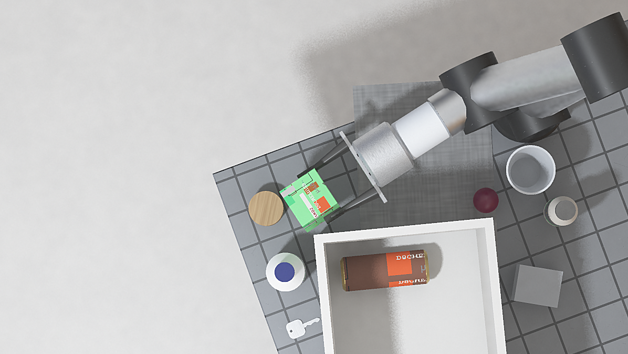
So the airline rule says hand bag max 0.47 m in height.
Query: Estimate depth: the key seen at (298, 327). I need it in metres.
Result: 3.09
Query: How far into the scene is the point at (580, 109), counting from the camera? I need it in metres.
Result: 3.1
